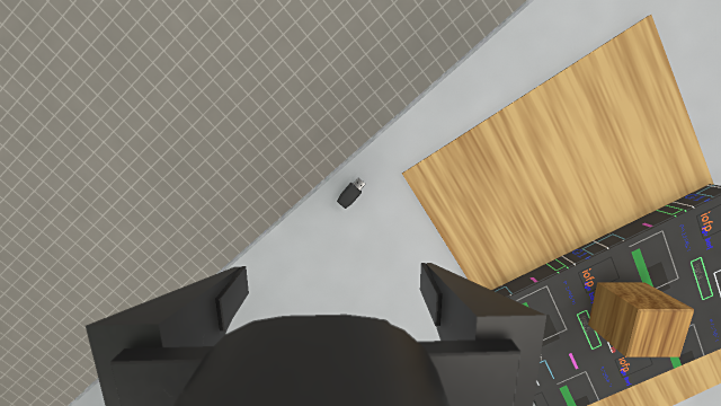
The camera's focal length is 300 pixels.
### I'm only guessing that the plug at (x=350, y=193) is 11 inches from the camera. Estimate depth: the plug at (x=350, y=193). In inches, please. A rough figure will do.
Approximately 9 inches.

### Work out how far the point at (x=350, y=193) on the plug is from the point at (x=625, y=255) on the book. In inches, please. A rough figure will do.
That's roughly 9 inches.

